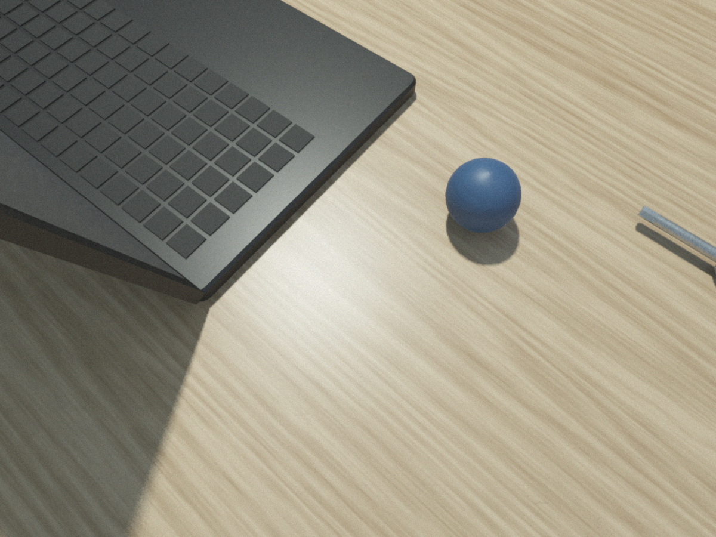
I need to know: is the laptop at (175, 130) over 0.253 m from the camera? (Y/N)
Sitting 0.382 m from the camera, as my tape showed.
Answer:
Y.
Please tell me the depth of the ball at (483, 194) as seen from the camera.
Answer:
0.325 m.
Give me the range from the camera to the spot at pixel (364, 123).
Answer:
0.387 m.
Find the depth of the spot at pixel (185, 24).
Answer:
0.431 m.
